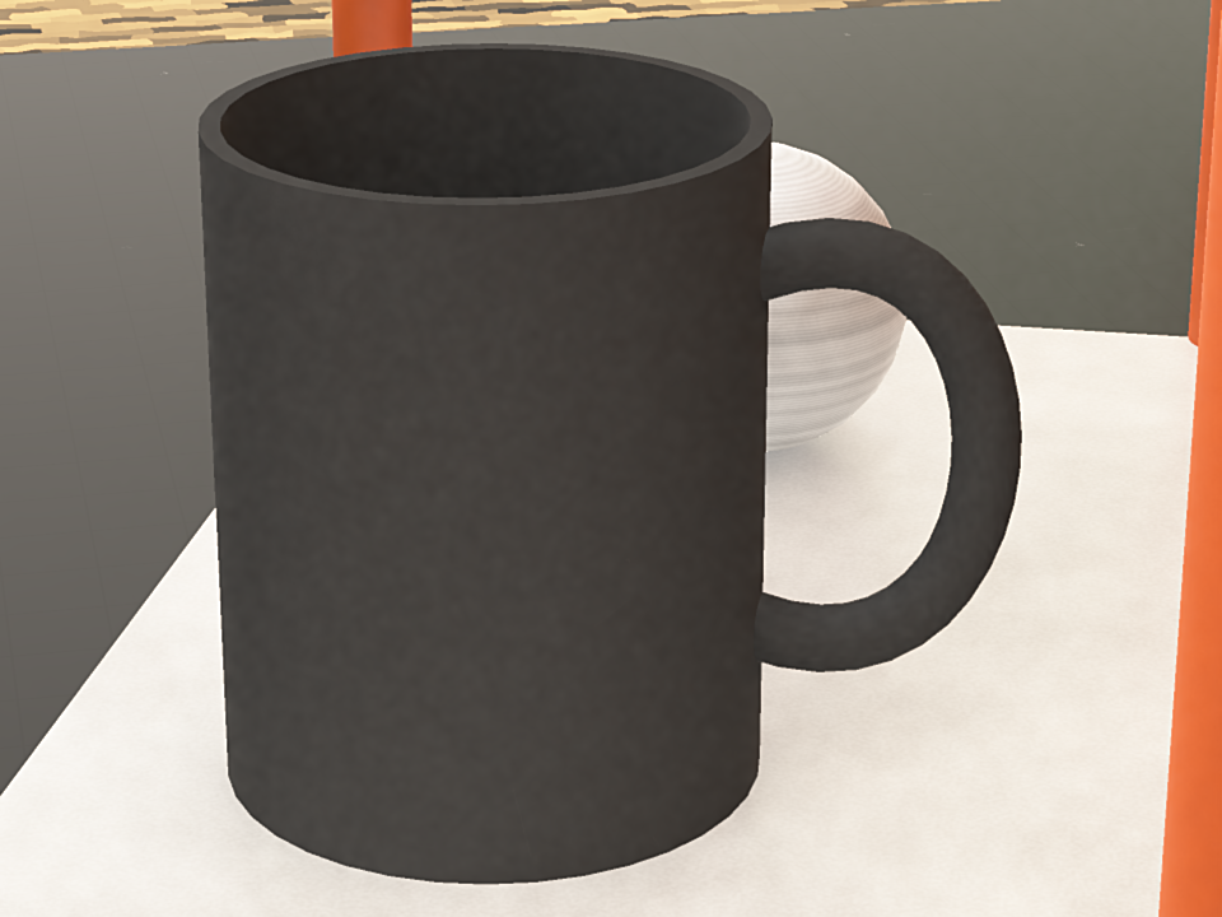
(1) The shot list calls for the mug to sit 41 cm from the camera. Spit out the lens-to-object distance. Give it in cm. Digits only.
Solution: 45.1
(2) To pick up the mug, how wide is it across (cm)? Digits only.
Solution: 11.4
